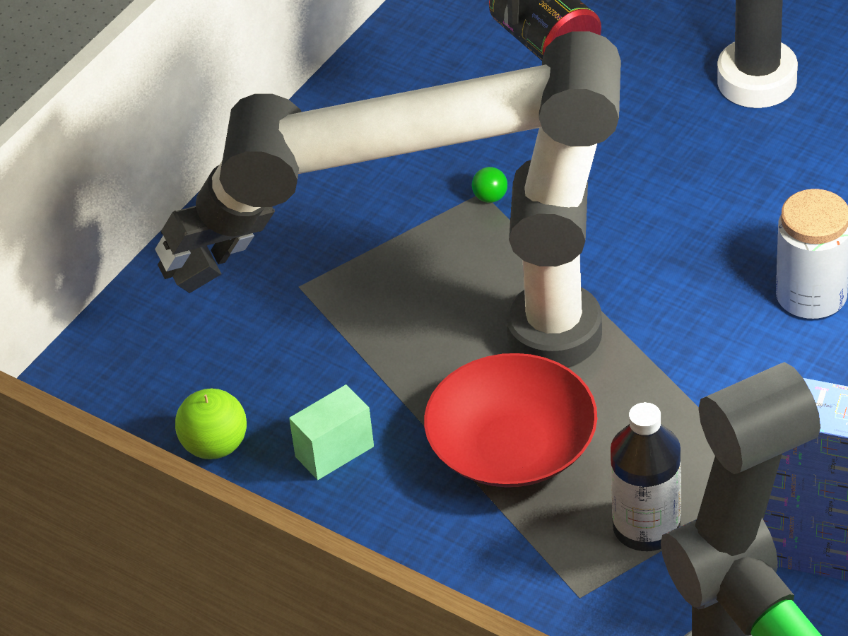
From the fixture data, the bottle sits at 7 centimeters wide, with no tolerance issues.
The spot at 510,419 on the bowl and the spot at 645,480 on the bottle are 26 centimeters apart.
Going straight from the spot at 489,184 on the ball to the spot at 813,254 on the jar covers 42 centimeters.
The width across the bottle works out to 7 centimeters.
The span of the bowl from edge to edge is 19 centimeters.
